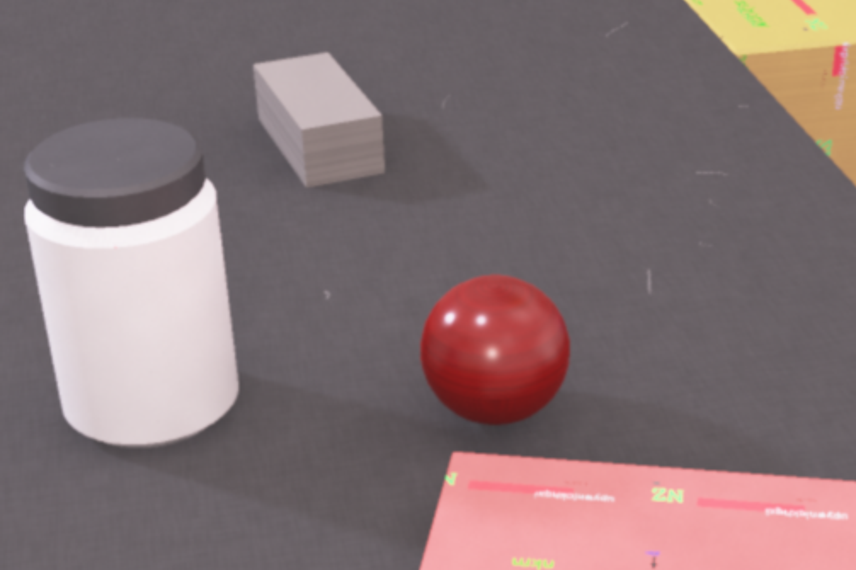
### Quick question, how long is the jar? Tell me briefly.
Maybe 5 inches.

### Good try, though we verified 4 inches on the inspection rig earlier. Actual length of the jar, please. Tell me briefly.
It's 4 inches long.

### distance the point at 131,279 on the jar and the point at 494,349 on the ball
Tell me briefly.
It comes to 4 inches.

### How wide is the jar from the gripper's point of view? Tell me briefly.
2 inches wide.

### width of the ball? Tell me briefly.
2 inches wide.

